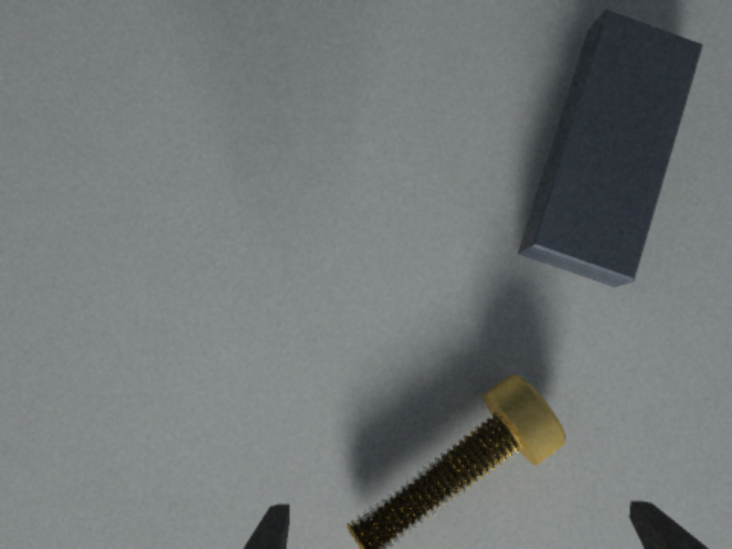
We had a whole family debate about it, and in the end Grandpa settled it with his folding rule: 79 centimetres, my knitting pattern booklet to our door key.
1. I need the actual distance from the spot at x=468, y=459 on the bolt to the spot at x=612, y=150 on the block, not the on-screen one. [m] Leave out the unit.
0.092
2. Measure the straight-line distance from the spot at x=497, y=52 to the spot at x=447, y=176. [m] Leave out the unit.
0.04
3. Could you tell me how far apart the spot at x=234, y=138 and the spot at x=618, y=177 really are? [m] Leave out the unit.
0.107
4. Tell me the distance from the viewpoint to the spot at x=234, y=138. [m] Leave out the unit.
0.226
